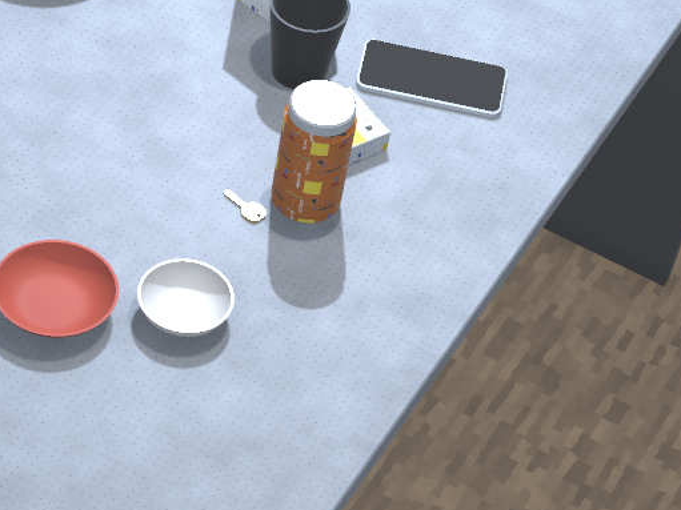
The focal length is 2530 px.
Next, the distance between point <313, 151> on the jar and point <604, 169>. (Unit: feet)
4 feet.

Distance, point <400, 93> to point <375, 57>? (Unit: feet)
0.2 feet.

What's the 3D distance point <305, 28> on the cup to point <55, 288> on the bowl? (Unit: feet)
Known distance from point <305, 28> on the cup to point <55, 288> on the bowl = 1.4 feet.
1.4 feet.

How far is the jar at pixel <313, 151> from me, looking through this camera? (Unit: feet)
7.9 feet.

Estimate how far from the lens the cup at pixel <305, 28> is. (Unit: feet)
8.6 feet.

